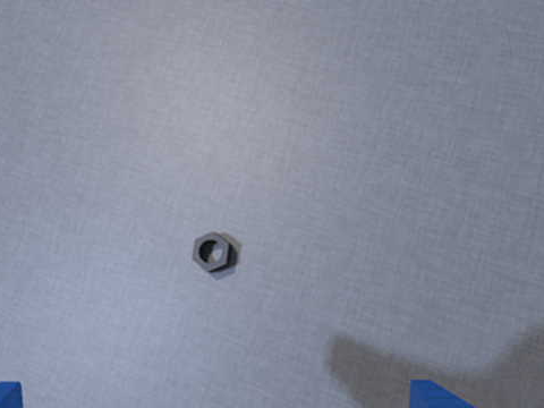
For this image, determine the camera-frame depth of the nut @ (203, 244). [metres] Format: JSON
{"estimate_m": 0.244}

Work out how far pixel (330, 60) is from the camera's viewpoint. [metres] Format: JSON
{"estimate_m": 0.257}

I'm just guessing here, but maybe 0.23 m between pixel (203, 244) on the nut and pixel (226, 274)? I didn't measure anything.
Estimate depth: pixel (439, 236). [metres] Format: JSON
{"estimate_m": 0.234}

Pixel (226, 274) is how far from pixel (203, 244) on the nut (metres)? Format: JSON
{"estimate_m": 0.018}

